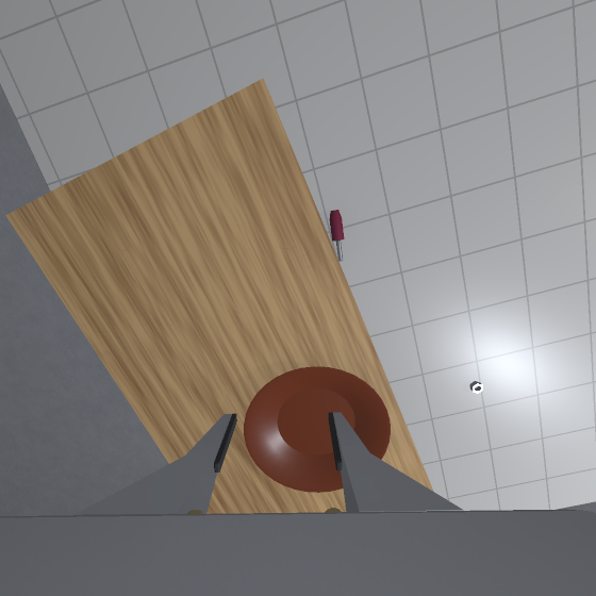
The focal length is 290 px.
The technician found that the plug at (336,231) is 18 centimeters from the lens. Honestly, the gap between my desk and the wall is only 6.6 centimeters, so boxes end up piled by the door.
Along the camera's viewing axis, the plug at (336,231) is 18 centimeters out.
